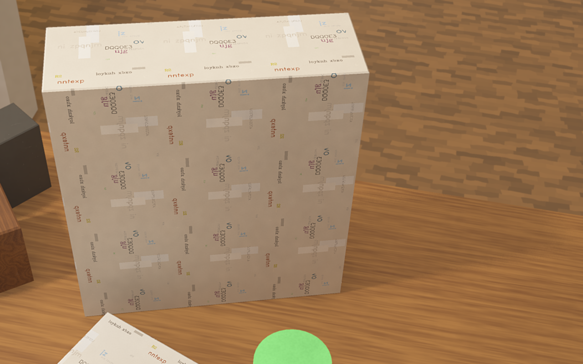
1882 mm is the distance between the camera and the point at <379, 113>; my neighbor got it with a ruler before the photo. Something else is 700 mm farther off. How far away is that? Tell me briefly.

It works out to 2582 mm.

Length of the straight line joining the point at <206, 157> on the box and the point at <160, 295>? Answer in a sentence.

Taking depth into account, the point at <206, 157> on the box and the point at <160, 295> are 115 mm apart.

